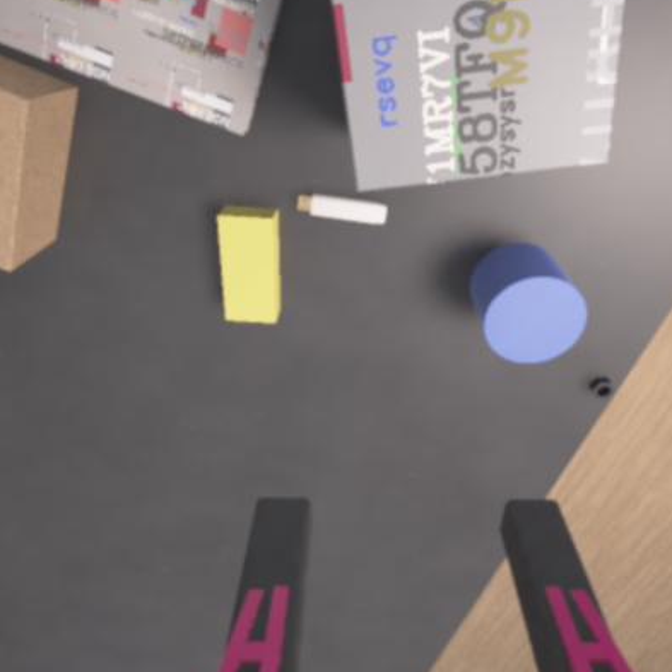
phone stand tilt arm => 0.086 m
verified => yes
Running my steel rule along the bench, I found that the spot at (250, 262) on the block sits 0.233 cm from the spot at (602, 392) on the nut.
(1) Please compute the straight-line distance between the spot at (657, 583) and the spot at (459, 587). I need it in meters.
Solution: 1.967 m.
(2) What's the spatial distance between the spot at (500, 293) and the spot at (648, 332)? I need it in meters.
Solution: 0.123 m.
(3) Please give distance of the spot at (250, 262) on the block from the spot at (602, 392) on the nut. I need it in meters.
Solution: I think there's been a mix-up: it looks like 0.233 m, not 0.233 cm.
